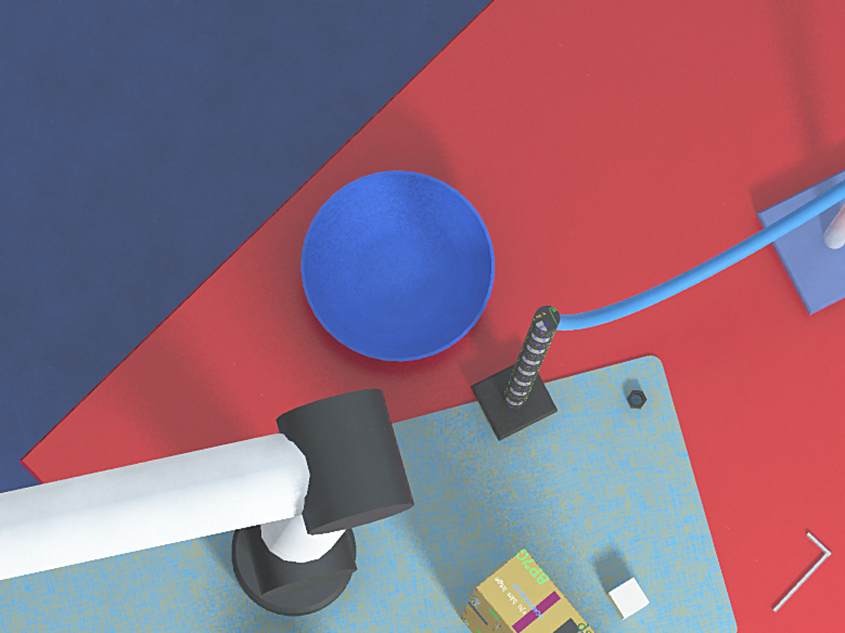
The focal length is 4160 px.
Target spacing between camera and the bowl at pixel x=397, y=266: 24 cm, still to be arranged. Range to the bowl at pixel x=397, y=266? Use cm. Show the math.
Actual size: about 17.6 cm
Edges: (330, 333), (465, 198)
Apparent size = sqrt((465 - 330)^2 + (333 - 198)^2) = 191 px
Depth = focal length * actual size / apparent size = 4160 * 17.6 / 191 = 383.3 cm
